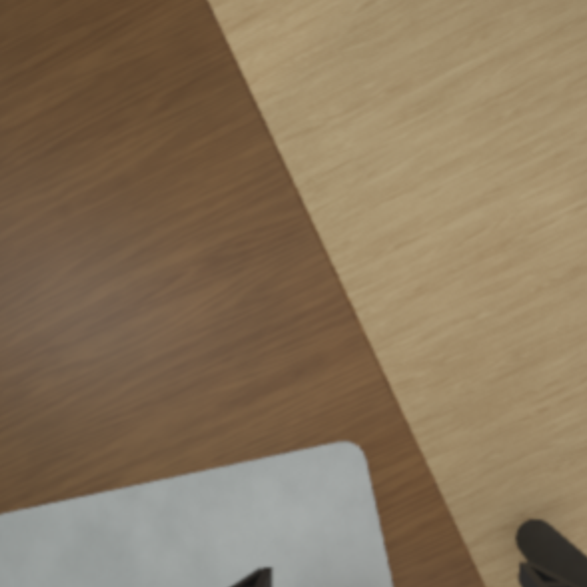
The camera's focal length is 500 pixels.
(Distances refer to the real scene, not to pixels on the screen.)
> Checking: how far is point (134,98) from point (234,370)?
Close to 7 in.
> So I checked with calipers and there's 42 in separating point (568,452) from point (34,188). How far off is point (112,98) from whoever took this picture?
13 in.
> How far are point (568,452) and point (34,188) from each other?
Straight line: 42 in.
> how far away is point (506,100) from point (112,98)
43 in
